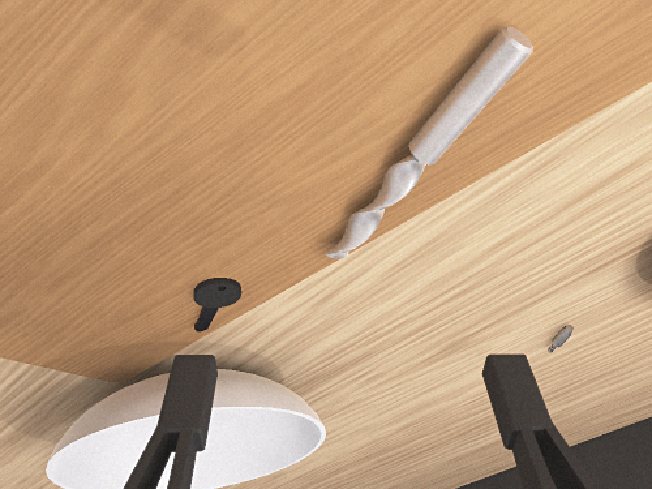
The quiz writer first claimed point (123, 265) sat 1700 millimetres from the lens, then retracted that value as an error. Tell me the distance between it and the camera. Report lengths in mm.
The camera is separated from point (123, 265) by 248 millimetres.
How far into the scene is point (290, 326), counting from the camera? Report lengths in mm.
The depth of point (290, 326) is 324 millimetres.
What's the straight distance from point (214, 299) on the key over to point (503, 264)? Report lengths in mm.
Taking depth into account, point (214, 299) on the key and point (503, 264) are 152 millimetres apart.
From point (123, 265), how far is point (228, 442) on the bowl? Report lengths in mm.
The direct distance between point (228, 442) on the bowl and point (123, 265) works out to 213 millimetres.
